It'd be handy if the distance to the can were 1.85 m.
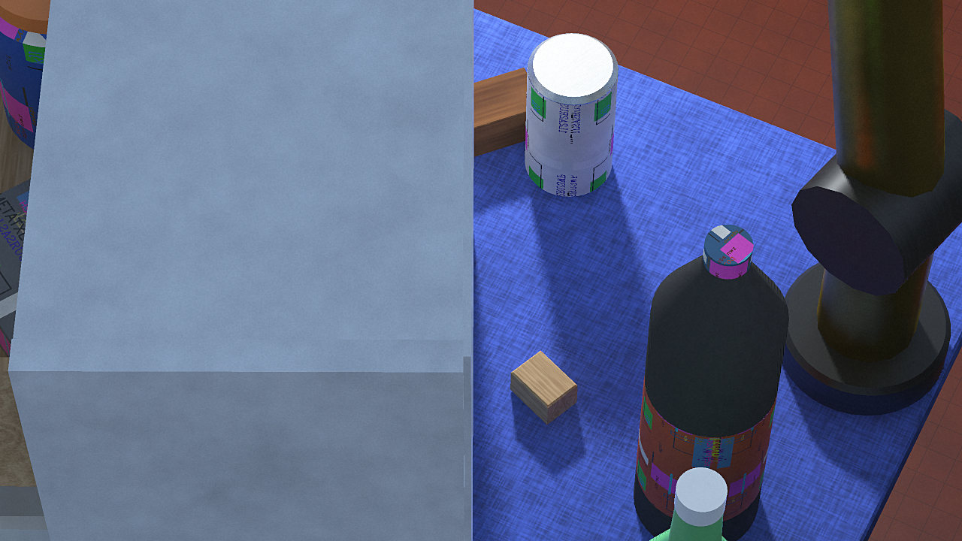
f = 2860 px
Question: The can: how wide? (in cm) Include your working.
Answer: Distance ≈ 209.0 cm
Edge pixels: (526, 112), (614, 118)
Apparent size = √((614 − 526)² + (118 − 112)²) = 88 px
Physical size = distance × apparent size ÷ focal length = 209.0 × 88 ÷ 2860 = 6.4 cm
